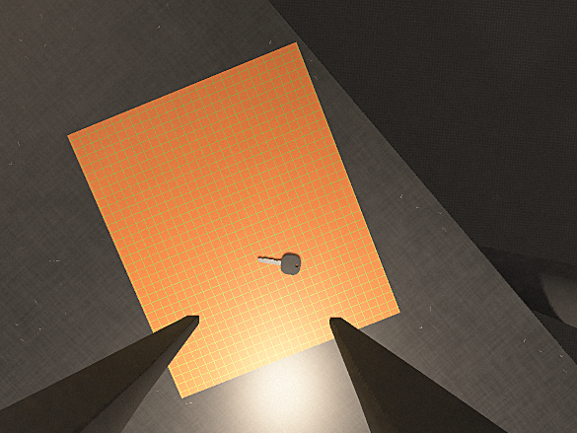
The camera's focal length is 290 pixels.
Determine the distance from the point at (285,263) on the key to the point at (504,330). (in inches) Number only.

12.2

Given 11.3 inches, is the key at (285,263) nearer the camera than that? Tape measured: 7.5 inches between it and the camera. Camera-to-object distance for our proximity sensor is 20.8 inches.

Yes

